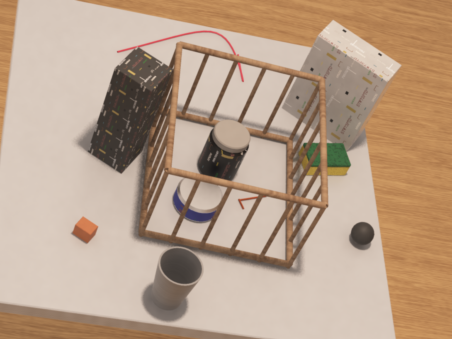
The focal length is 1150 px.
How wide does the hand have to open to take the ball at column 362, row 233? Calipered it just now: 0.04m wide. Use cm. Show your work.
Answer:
Actual size = 4.0 cm (your figure)
Answer: 4.0 cm
